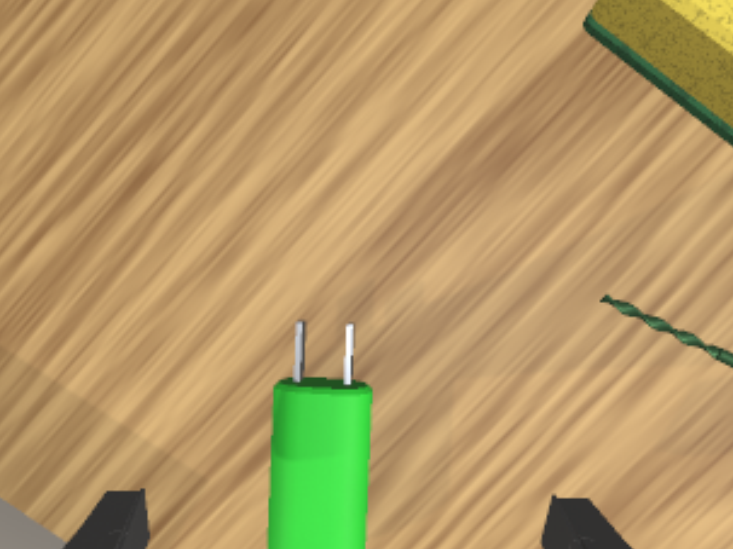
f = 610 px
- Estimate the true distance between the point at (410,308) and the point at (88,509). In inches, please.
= 4.3
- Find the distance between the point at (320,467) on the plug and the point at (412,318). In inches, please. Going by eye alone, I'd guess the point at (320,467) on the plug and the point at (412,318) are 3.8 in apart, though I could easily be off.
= 1.8
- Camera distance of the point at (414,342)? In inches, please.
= 6.4
